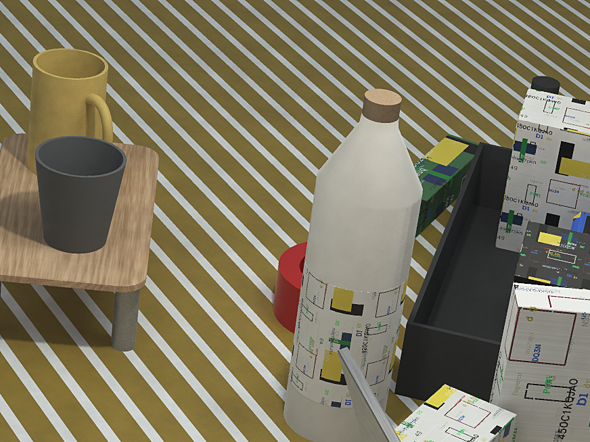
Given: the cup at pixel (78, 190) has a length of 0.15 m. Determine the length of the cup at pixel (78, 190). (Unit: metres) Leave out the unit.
0.15
